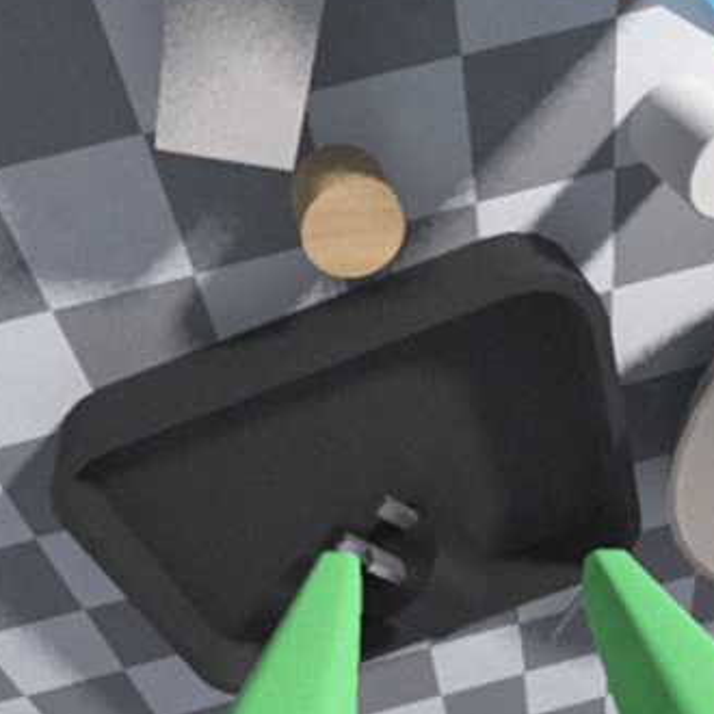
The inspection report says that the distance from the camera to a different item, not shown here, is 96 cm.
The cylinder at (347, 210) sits 23 cm from the camera.
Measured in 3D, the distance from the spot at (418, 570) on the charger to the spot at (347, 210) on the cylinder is 13 cm.
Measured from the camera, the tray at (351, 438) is 30 cm away.
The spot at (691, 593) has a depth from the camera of 40 cm.
